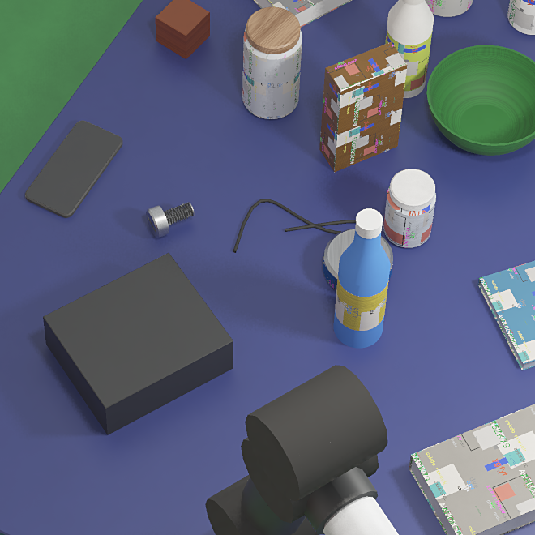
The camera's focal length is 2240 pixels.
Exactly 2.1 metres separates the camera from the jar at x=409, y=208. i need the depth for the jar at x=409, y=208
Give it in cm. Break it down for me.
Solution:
Depth = 210.0 cm (from the question)
So the depth is 210.0 cm.
